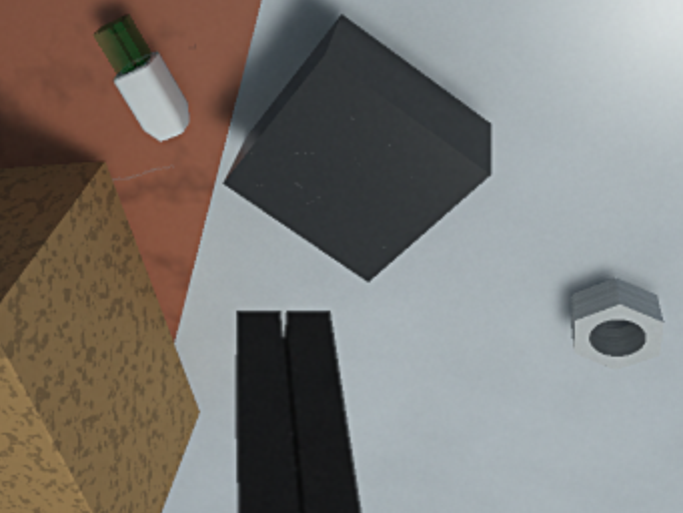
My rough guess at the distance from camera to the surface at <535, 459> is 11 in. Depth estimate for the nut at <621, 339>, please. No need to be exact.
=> roughly 11 in
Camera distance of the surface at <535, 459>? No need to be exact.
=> roughly 13 in
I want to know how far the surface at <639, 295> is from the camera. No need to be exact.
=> roughly 11 in
